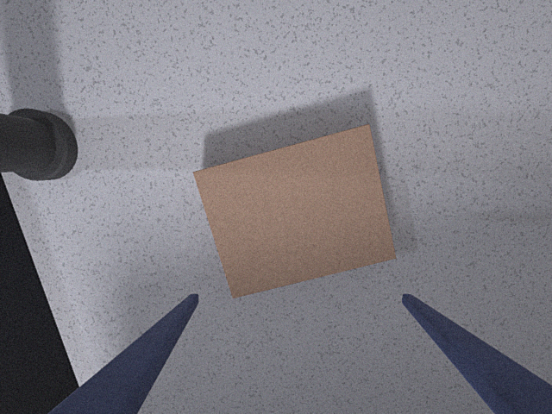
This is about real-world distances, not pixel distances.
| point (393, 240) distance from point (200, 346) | 32.7 cm. |
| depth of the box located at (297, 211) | 31.2 cm. |
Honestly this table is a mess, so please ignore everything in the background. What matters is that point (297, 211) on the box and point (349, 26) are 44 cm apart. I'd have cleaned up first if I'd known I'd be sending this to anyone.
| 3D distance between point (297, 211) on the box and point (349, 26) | 44 cm. |
